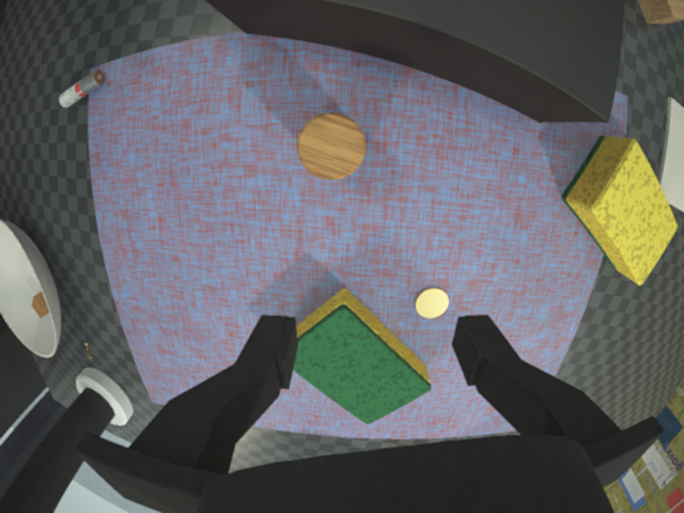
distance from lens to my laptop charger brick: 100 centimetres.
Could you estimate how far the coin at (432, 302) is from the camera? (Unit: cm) 21.8
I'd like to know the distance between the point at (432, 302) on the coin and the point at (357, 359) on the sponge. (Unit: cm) 6.8
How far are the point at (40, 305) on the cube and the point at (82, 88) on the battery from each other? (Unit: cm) 24.5
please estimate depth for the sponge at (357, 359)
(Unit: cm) 20.6
